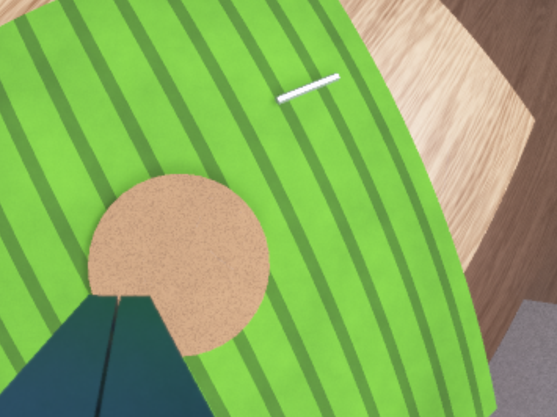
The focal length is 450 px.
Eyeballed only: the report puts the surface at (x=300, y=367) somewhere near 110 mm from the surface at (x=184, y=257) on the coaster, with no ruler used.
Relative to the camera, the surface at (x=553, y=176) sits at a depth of 1662 mm.
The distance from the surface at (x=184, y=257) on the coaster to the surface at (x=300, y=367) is 93 mm.
